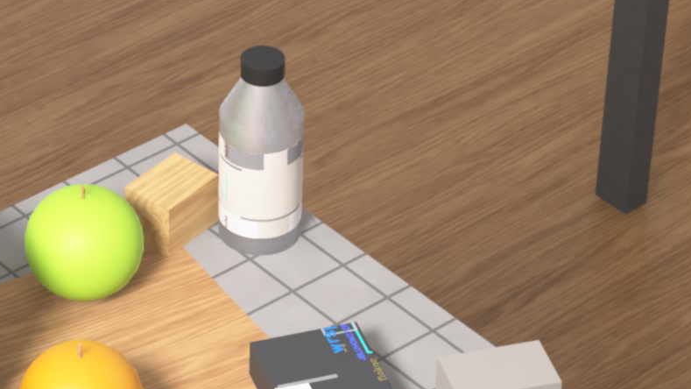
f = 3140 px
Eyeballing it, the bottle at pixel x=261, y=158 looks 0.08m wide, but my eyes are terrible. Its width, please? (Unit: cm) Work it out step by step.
Depth: about 212.9 cm
Opposite edges: (219, 150), (302, 151)
Apparent span = sqrt((302 - 219)^2 + (151 - 150)^2) = 83 px
Physical span = depth * apparent span / focal length = 212.9 * 83 / 3140 = 5.6 cm
